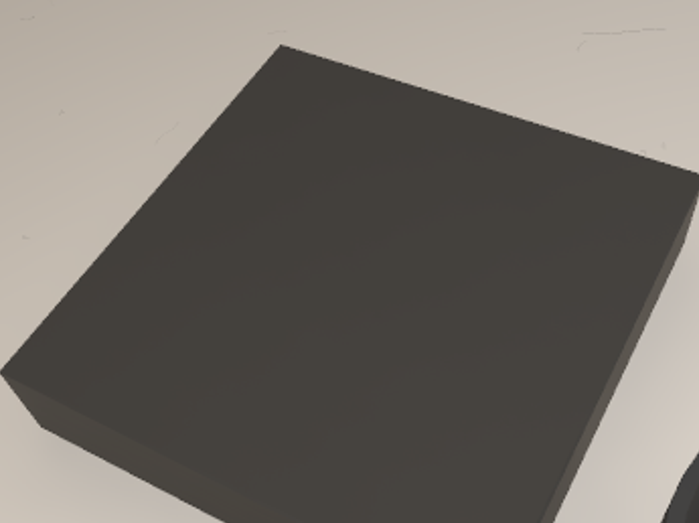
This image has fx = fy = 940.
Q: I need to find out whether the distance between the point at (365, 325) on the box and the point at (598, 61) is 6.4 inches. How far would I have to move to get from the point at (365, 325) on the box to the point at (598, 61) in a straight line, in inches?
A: 7.1
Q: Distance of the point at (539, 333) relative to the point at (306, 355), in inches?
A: 2.7
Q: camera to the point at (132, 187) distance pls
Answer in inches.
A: 14.6
